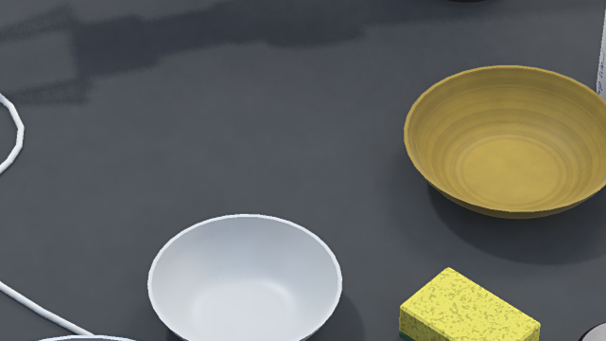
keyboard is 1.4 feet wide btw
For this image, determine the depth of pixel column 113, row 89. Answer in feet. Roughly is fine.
About 6 feet from the camera.
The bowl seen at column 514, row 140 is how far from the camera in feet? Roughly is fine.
Roughly 6 feet.
